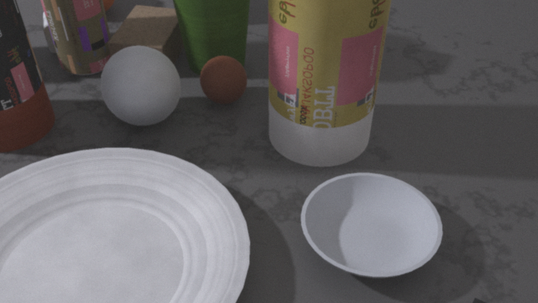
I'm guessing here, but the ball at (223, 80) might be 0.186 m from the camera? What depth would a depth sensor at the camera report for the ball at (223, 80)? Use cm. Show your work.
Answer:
True span ≈ 4.1 cm
Opposite edges: (200, 79), (246, 79)
Apparent span = 246 - 200 = 46 px
Focal length ≈ 560 px
Distance = focal length * true span / apparent span = 560 * 4.1 / 46 = 49.9 cm
